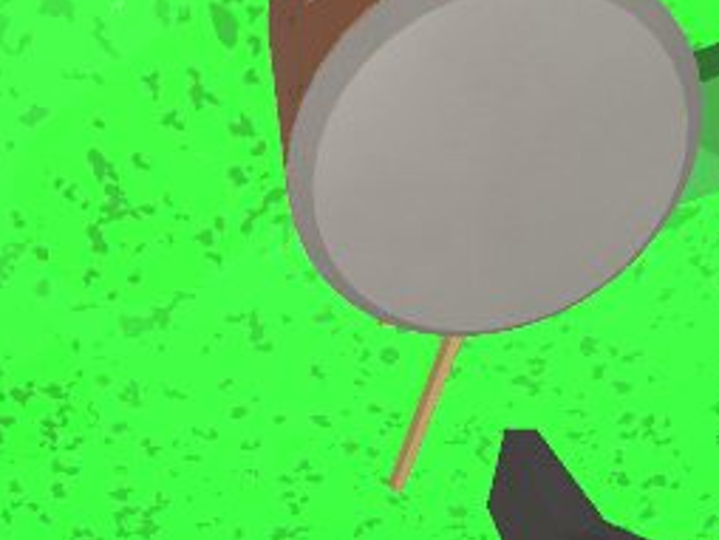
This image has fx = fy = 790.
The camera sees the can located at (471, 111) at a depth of 12.8 centimetres.
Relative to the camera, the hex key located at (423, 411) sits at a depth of 30.6 centimetres.
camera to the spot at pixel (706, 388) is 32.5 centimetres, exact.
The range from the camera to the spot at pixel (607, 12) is 12.4 centimetres.
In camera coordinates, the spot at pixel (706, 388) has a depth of 32.5 centimetres.
